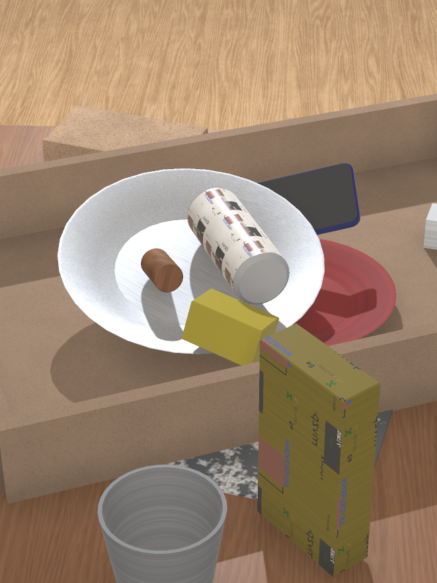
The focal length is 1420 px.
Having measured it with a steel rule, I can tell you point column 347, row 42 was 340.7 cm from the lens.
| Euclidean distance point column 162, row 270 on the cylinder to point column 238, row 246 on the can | 6.6 cm |
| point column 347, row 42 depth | 340.7 cm |
